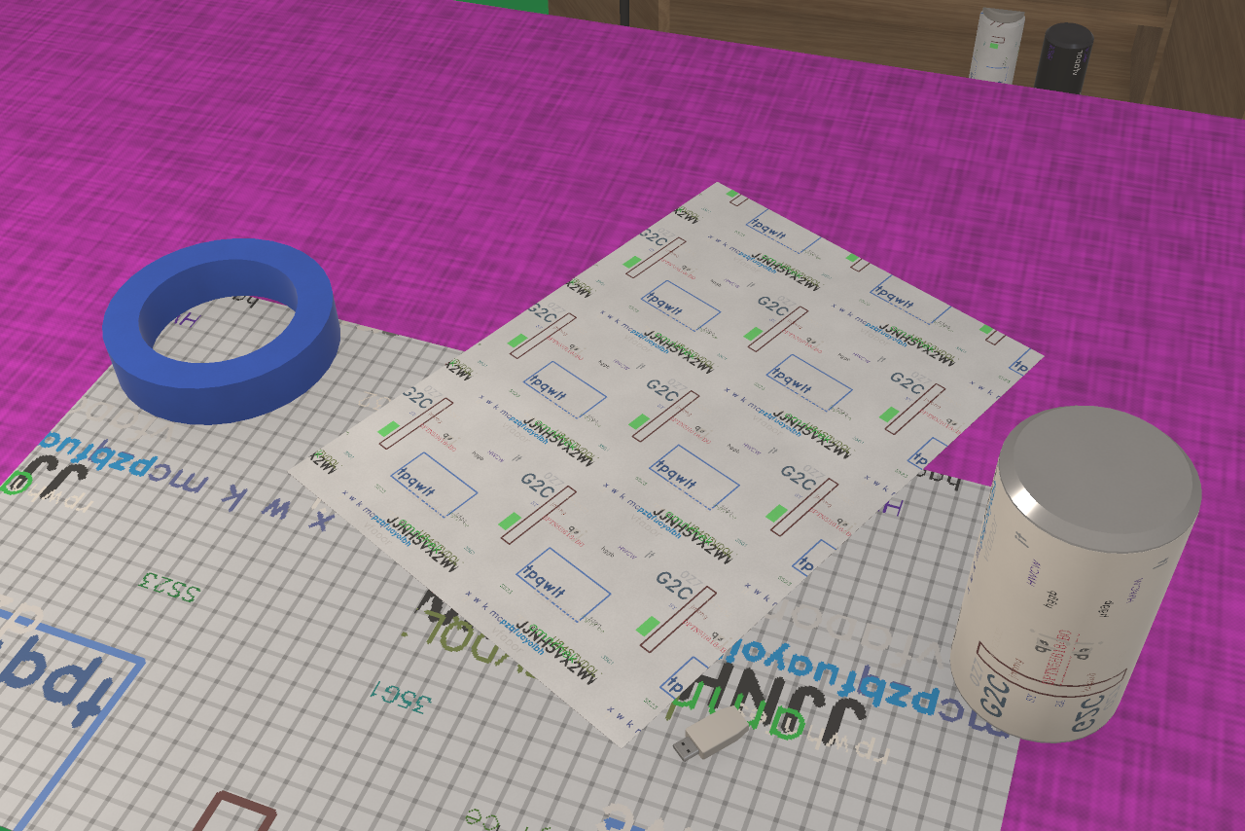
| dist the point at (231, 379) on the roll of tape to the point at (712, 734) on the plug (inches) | 11 |
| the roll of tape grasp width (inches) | 4 |
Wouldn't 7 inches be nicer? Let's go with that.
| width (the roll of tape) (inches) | 4 |
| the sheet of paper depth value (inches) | 26 |
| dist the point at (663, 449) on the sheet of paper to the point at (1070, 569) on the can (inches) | 9 |
